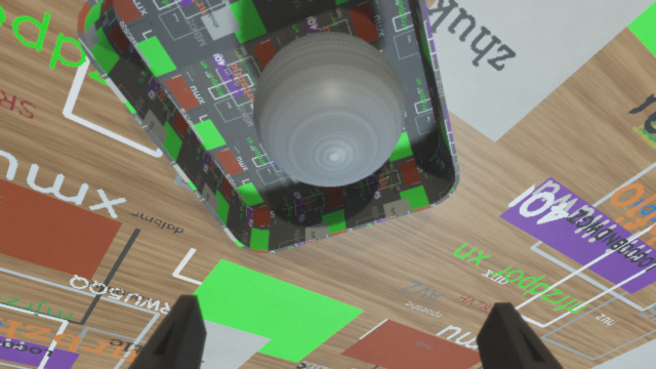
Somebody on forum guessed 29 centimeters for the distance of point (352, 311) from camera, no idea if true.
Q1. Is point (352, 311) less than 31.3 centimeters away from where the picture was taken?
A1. no

